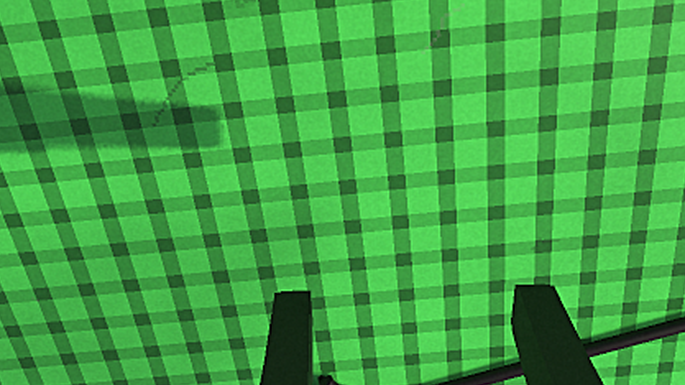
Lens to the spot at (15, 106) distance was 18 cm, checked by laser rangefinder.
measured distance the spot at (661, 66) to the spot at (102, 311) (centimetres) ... 15.6
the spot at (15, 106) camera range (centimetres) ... 18
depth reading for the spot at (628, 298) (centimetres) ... 21.6
